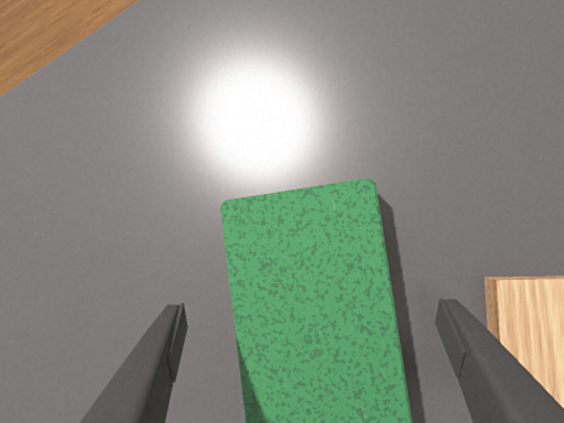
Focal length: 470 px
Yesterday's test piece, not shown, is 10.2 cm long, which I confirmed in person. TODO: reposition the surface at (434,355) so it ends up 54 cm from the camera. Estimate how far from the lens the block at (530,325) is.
It's about 18.7 cm away.
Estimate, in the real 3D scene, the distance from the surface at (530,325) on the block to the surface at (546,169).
Roughly 7 cm in a straight line.
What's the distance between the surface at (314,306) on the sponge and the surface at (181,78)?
I'd say 13.4 cm.
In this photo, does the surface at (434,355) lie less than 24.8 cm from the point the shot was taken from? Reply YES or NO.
YES.
